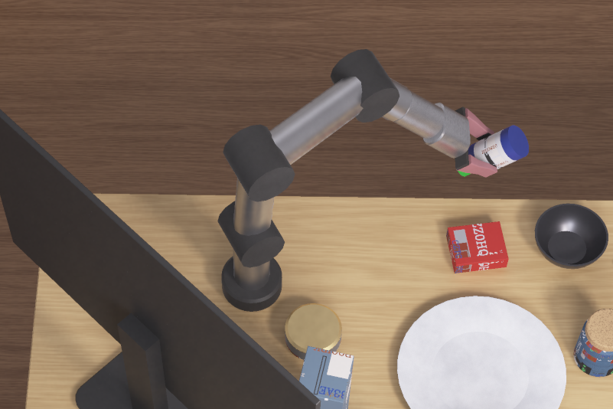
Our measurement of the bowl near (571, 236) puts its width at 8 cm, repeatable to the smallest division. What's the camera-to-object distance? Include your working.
Physical size: about 8.0 cm (given)
Edge pixels: (535, 236), (608, 236)
Size in the image = 608 - 535 = 73 px
Focal length: about 1570 px
Depth = focal length * physical size / size in the image = 1570 * 8.0 / 73 = 172.1 cm
